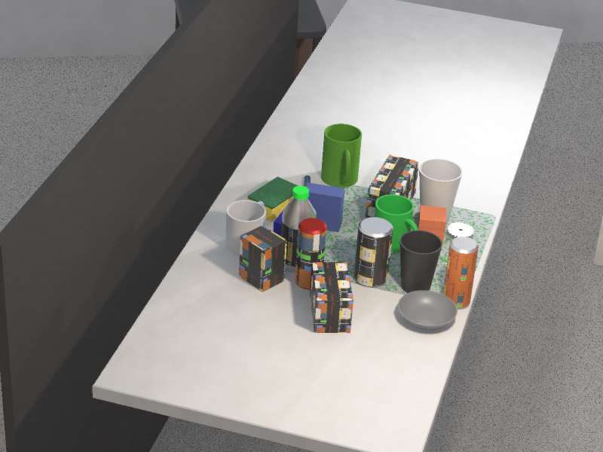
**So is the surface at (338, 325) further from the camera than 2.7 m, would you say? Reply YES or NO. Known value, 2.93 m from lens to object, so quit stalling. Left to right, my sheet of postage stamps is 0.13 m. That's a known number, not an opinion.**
YES.

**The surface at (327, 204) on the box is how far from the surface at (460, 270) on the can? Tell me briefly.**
Straight line: 0.39 m.

